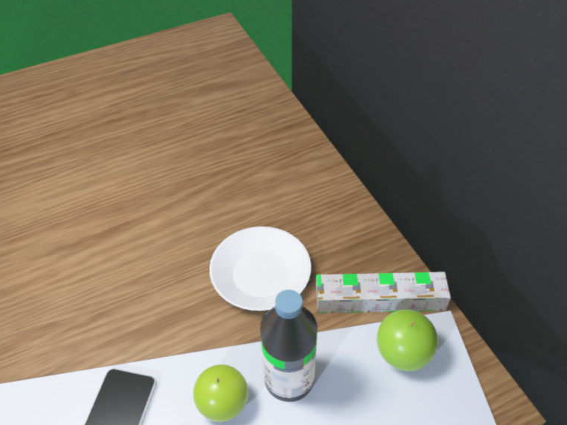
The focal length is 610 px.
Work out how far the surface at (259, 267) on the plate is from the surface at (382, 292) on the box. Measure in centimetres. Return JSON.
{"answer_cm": 19.4}
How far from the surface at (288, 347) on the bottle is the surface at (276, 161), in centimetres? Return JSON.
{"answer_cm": 46.9}
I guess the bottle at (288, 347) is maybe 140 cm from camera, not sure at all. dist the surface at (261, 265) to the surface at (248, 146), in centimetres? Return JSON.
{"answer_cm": 27.1}
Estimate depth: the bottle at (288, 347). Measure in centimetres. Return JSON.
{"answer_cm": 69}
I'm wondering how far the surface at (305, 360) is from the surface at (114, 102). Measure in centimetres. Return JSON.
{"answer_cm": 71.3}
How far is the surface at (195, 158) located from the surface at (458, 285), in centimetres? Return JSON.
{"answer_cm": 57.2}
